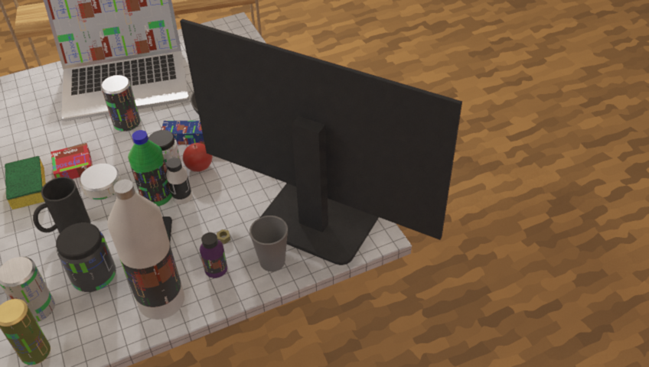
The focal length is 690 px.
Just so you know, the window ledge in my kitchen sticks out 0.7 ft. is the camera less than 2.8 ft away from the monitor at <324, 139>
no
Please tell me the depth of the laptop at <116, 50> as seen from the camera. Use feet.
6
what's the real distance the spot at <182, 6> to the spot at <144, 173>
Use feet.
3.7
